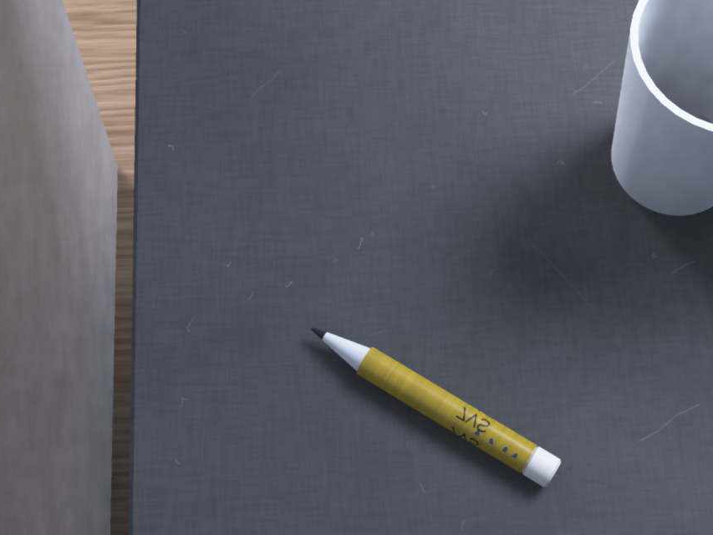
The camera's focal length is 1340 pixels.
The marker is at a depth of 56.2 cm.
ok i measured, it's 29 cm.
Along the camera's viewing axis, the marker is 29 cm out.
